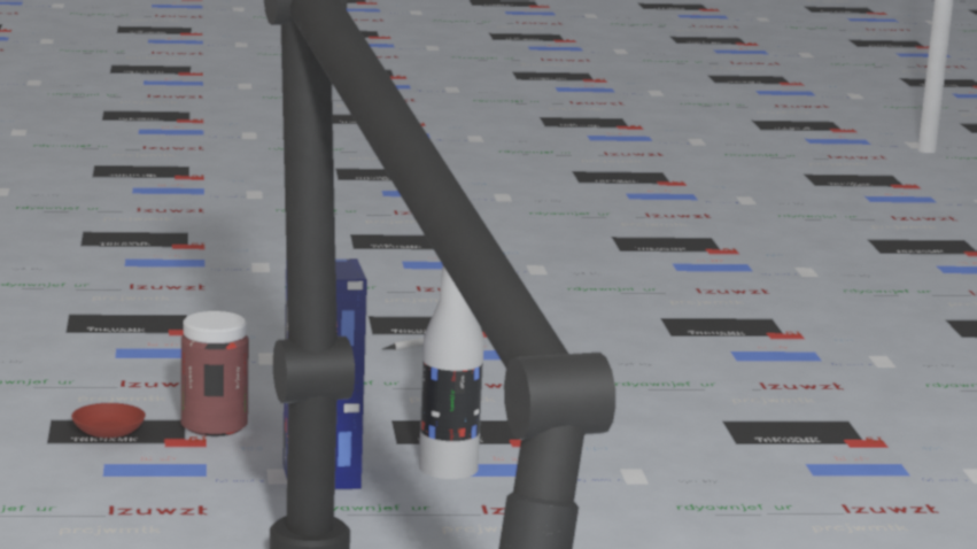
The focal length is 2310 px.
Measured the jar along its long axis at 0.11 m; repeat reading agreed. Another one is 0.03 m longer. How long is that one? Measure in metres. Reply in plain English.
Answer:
That comes to 0.14 m.
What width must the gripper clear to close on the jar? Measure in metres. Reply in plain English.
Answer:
Width-wise, the jar comes in at 0.06 m.
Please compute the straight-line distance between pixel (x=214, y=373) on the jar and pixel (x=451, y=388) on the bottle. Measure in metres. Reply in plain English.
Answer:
Measured point to point, pixel (x=214, y=373) on the jar and pixel (x=451, y=388) on the bottle are 0.22 m apart.
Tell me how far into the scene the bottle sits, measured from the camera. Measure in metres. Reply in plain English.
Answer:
The bottle is at a depth of 1.95 m.
